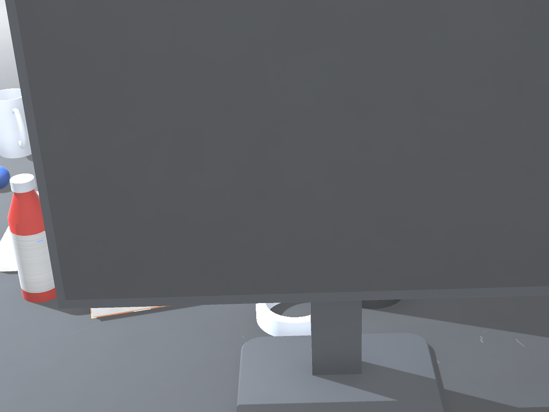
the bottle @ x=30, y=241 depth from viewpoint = 115 cm
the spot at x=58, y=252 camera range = 93 cm
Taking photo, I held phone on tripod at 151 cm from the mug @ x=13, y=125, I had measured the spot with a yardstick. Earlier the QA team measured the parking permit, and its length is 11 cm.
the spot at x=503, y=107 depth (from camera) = 81 cm
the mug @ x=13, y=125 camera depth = 151 cm
